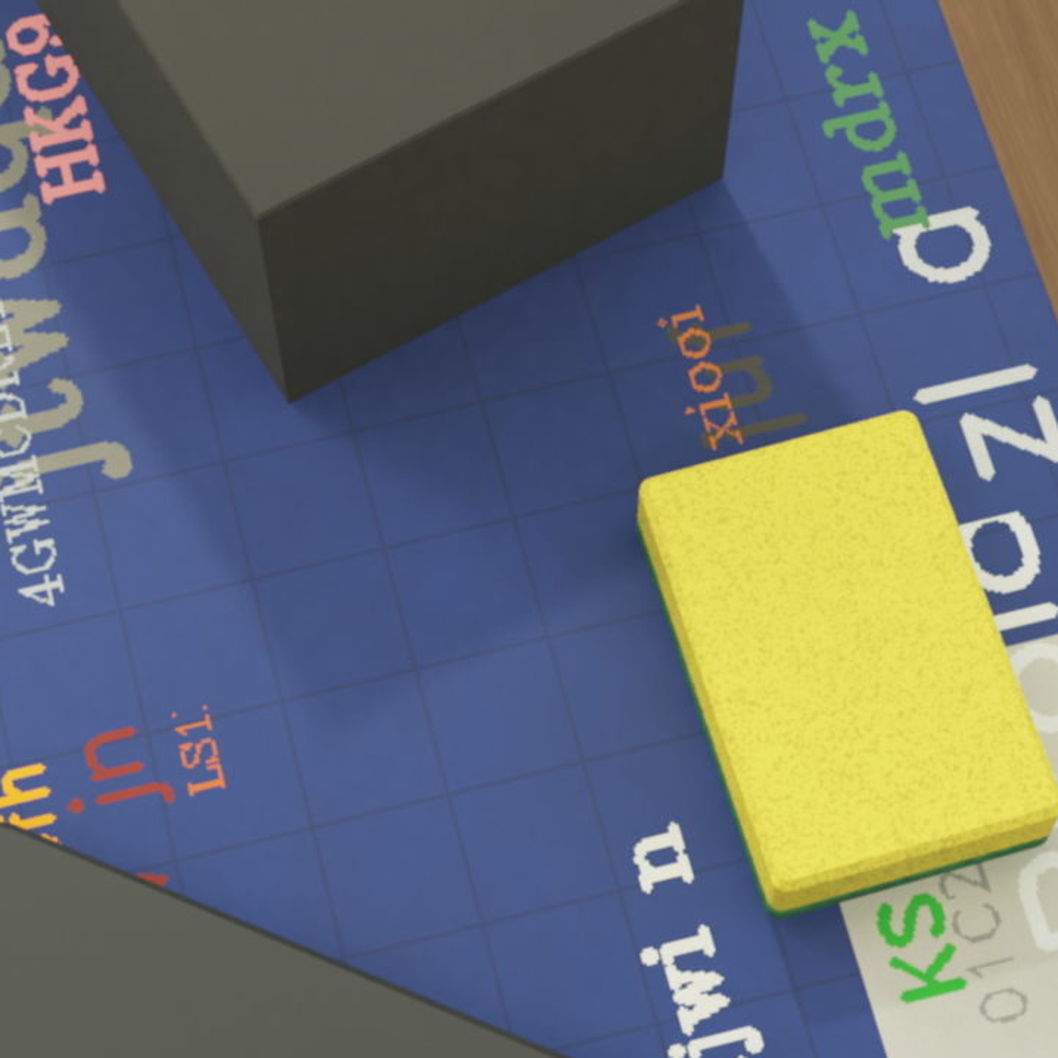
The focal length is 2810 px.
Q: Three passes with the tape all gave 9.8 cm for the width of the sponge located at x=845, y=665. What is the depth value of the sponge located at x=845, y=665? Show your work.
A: Real size ≈ 9.8 cm (your figure)
Edge pixels: (699, 711), (991, 612)
Size in the image = √((991 − 699)² + (711 − 612)²) = 308 px
Depth = focal length × real size / size in the image = 2810 × 9.8 / 308 = 89.4 cm
